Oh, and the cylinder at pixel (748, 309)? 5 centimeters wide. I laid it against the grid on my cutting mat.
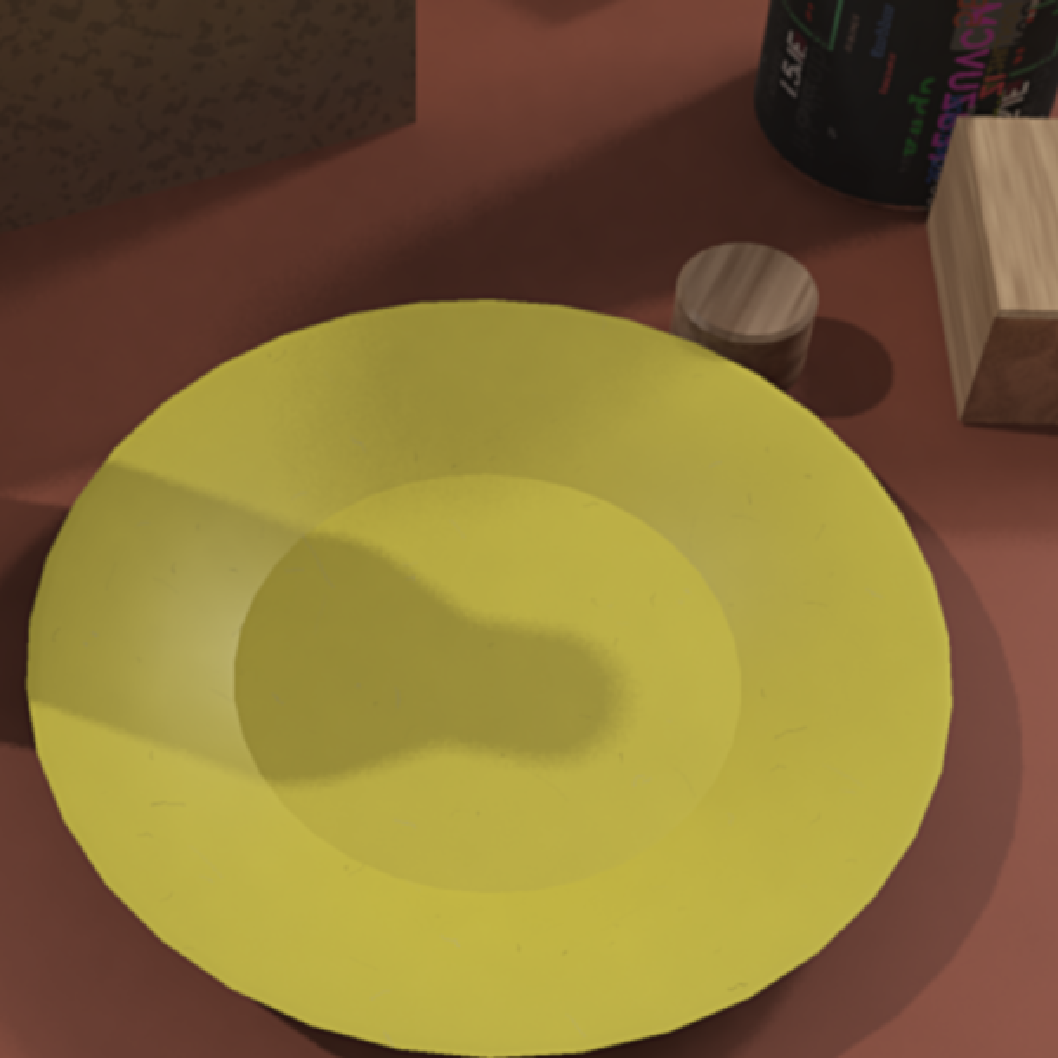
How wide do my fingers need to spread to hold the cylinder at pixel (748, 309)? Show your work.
Real span ≈ 5.0 cm (as stated)
Answer: 5.0 cm
